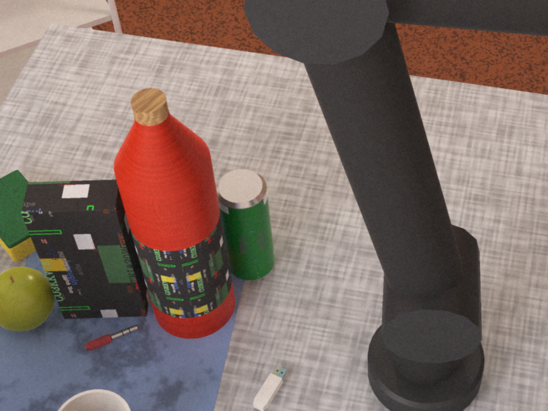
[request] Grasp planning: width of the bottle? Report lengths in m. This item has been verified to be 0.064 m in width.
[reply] 0.064 m
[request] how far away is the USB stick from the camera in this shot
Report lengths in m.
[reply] around 0.781 m
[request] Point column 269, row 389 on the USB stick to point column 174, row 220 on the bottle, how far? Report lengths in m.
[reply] around 0.163 m
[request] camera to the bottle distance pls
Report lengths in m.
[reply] around 0.701 m
